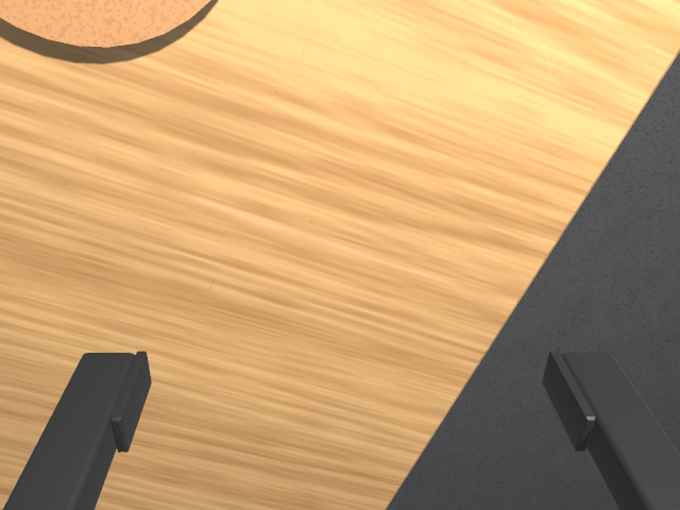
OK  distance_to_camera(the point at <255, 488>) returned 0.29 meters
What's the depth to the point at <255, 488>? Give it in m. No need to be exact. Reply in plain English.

Using the given value, 0.29 meters.

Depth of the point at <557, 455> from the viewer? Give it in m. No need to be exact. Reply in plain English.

The camera is 1.53 meters from the point at <557, 455>.

